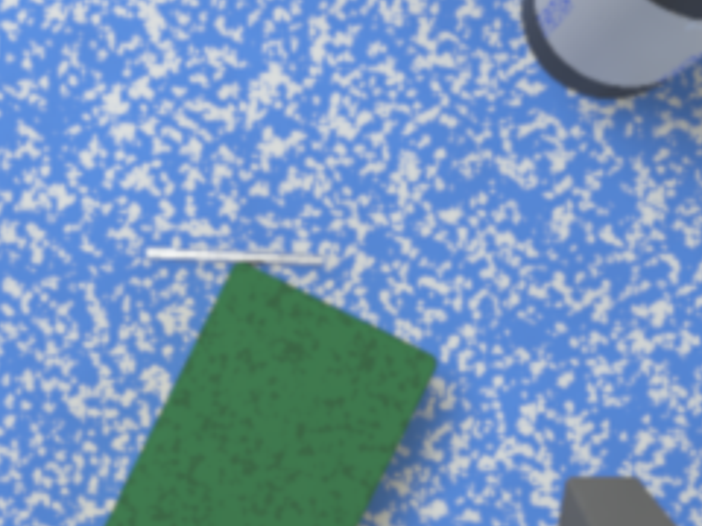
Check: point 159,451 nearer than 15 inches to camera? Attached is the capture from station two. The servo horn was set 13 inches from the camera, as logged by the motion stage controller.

Yes

